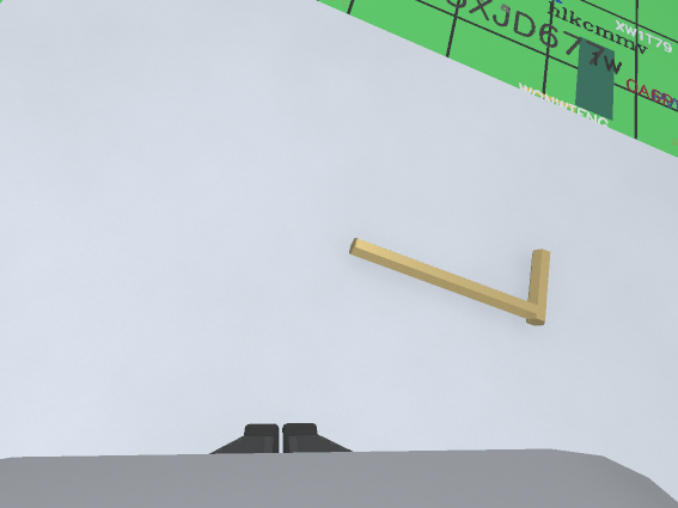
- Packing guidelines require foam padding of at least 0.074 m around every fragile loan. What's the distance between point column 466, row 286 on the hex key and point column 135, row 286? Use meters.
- approx. 0.089 m
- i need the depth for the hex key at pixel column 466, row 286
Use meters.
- approx. 0.162 m
